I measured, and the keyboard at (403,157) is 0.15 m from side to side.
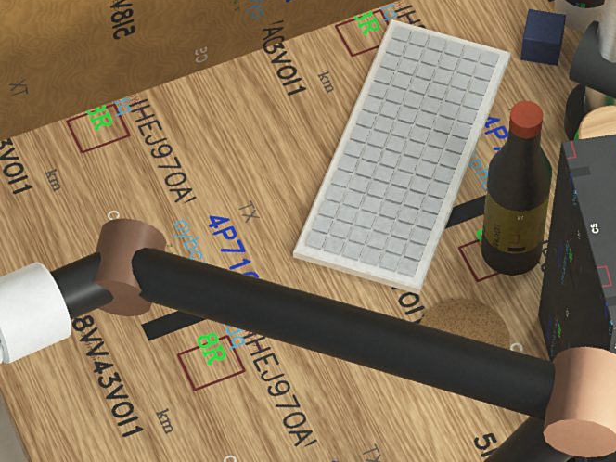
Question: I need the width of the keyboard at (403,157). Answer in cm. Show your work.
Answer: Physical size = 15.0 cm (from the question)
There's nothing to calculate: the width is 15.0 cm.
